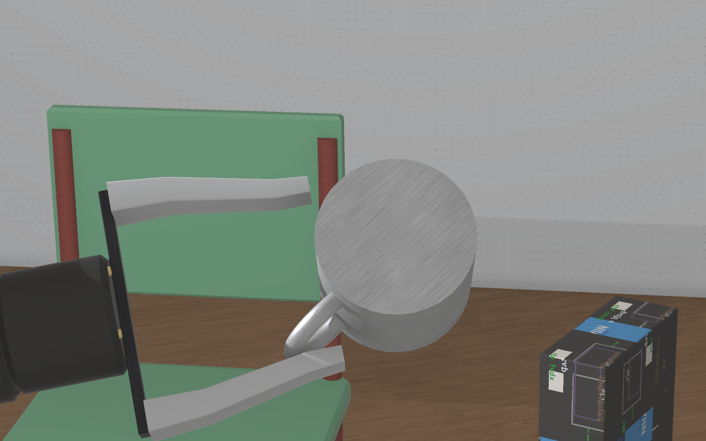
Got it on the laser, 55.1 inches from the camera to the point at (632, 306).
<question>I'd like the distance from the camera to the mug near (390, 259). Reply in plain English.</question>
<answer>29.2 inches.</answer>
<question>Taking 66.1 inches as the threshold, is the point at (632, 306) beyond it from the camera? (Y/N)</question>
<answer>N.</answer>
